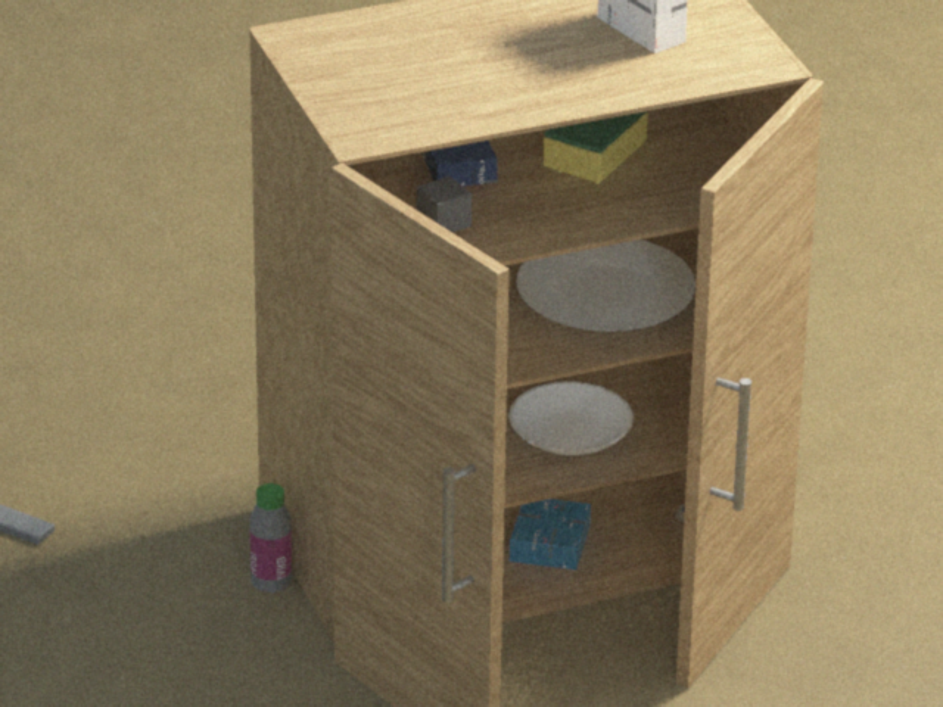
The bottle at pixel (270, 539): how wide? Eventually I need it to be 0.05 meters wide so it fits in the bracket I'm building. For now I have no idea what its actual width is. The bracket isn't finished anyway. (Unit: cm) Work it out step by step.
Depth ~ 423.0 cm
Endpoints: (251, 537), (291, 537)
Size in pixels = 291 - 251 = 40 px
Focal length ~ 4090 px
Real size = depth * size in pixels / focal length = 423.0 * 40 / 4090 = 4.1 cm
